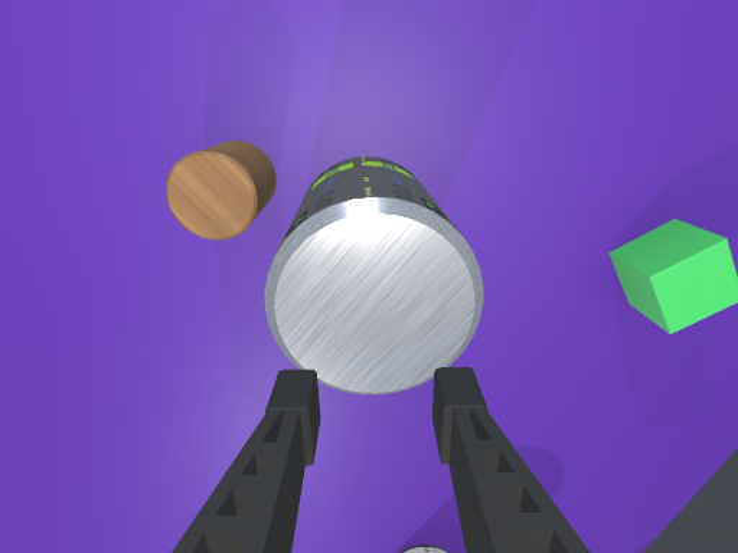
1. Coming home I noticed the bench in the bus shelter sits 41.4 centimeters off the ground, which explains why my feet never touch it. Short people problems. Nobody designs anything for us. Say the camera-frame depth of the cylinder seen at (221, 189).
Estimated at 18.1 centimeters.
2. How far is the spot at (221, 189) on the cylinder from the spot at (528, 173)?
Approximately 16.1 centimeters.
